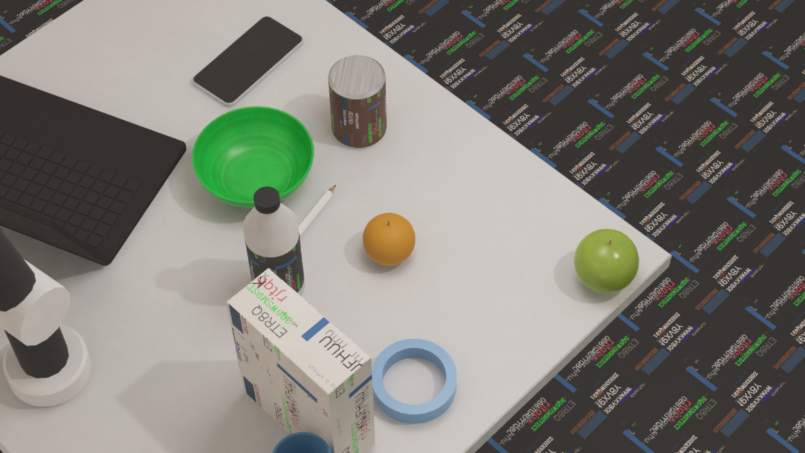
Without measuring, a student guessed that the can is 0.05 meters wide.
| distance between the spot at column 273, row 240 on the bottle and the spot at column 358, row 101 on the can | 0.26 meters |
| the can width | 0.07 meters |
